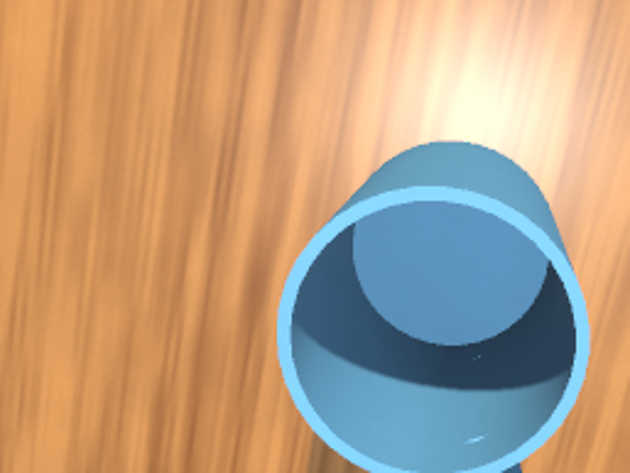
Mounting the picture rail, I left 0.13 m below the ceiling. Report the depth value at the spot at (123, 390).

approximately 0.336 m

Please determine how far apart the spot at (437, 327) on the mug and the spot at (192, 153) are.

approximately 0.094 m

